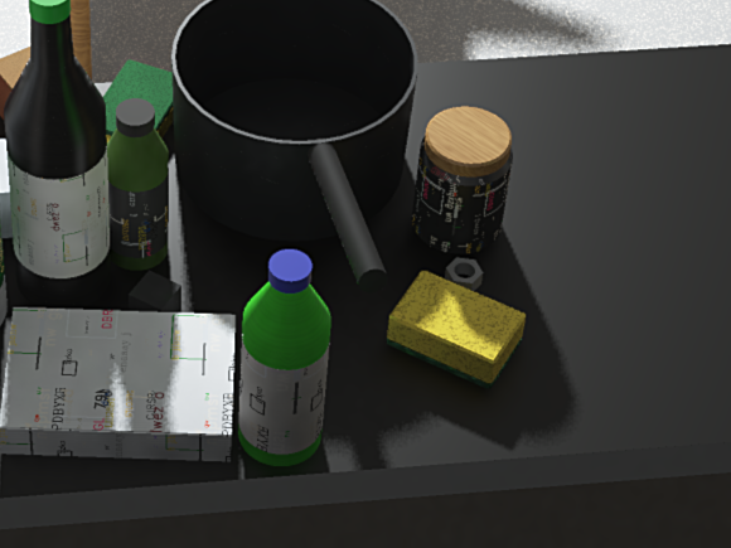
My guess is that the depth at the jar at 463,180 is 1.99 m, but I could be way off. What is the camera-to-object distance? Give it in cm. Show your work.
Real size ≈ 7.1 cm
Edge pixels: (418, 174), (506, 185)
Apparent size = √((506 - 418)² + (185 - 174)²) = 89 px
Focal length ≈ 2200 px
Distance from the camera = focal length · real size / apparent size = 2200 · 7.1 / 89 = 175.5 cm
